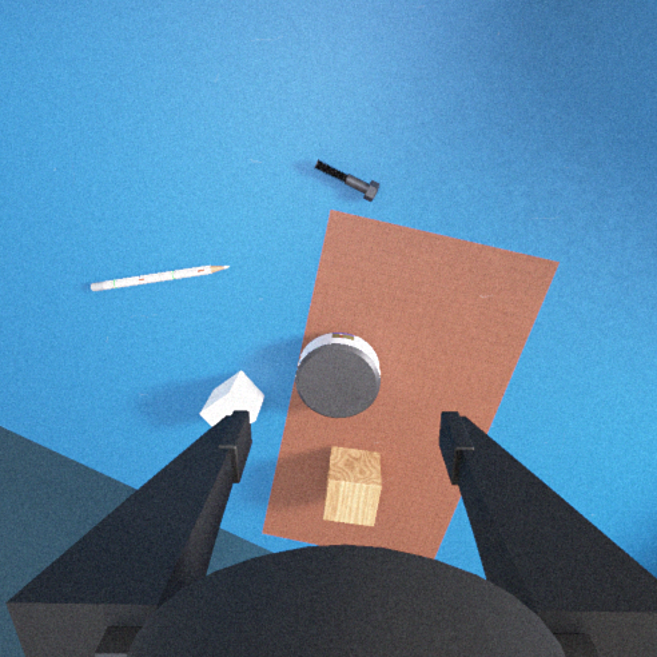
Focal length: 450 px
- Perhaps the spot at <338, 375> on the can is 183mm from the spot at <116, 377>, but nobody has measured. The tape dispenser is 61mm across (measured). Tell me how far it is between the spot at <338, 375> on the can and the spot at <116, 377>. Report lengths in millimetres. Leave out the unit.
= 251
